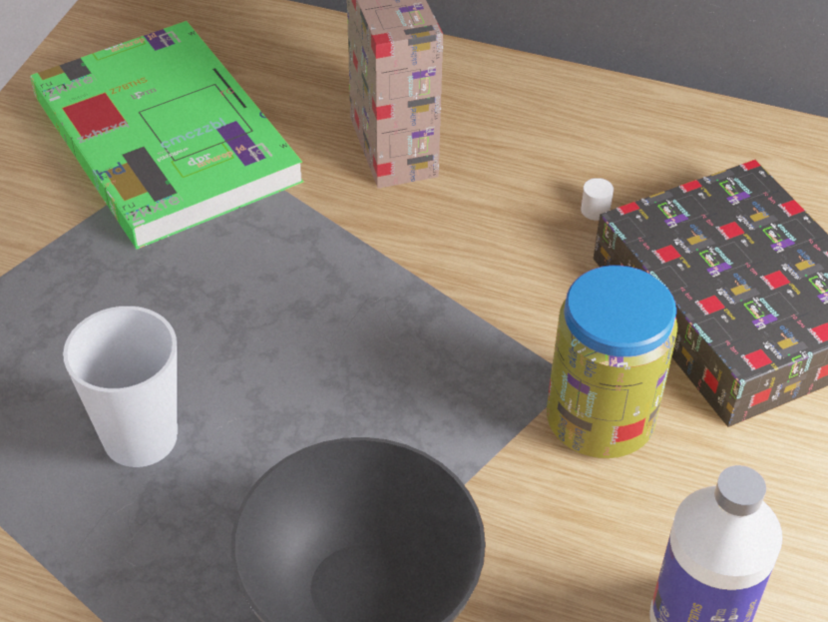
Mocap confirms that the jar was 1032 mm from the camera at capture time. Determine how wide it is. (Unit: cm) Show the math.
Distance = 103.2 cm (as stated)
Edge pixels: (553, 352), (666, 371)
Size in pixels = √((666 − 553)² + (371 − 352)²) = 115 px
Focal length ≈ 1410 px
Real size = distance × size in pixels ÷ focal length = 103.2 × 115 ÷ 1410 = 8.4 cm
